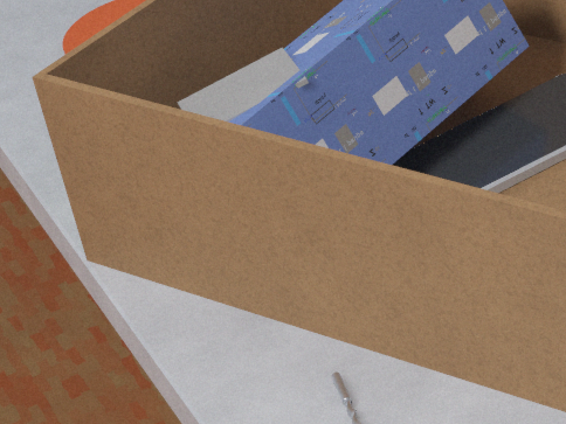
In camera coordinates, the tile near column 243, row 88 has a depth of 1.9 m.
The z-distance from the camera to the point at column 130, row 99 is 1.8 m.
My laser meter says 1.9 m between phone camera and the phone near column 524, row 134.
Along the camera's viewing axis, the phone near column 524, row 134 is 1.9 m out.
